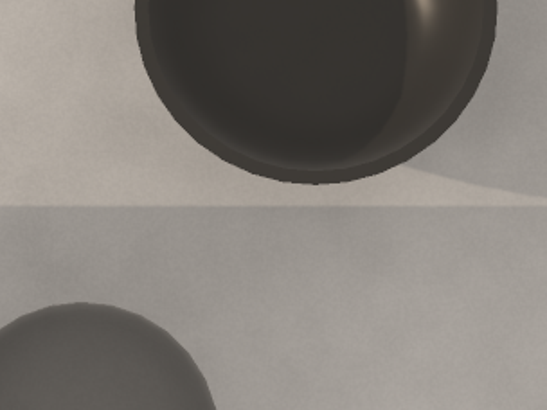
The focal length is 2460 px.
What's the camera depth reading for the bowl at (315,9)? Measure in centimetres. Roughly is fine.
55
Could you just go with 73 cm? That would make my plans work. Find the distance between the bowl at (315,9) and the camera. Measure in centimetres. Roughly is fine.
55
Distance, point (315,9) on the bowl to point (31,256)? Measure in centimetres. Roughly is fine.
8
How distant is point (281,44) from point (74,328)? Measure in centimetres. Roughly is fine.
9
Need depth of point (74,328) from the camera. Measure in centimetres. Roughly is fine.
49
